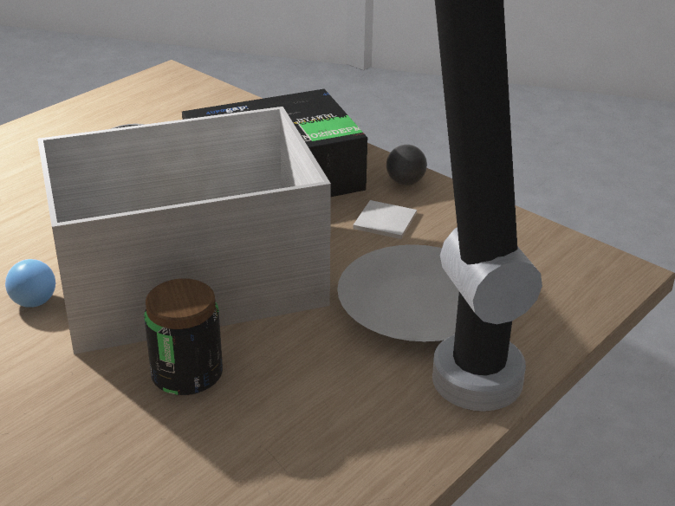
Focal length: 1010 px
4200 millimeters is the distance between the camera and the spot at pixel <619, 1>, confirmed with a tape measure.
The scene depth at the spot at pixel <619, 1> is 4200 millimeters.
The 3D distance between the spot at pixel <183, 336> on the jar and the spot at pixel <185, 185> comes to 384 millimeters.
